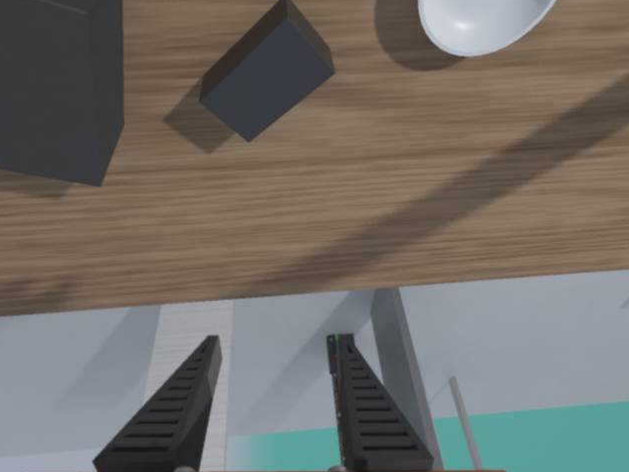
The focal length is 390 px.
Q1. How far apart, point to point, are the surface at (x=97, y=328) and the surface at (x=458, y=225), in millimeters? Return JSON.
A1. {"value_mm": 2241}

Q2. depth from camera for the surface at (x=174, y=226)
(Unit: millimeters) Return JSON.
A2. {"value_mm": 412}

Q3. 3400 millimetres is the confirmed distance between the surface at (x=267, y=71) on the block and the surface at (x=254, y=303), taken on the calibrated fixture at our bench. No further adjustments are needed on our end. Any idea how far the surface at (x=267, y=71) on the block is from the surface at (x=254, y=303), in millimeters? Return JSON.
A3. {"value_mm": 3400}

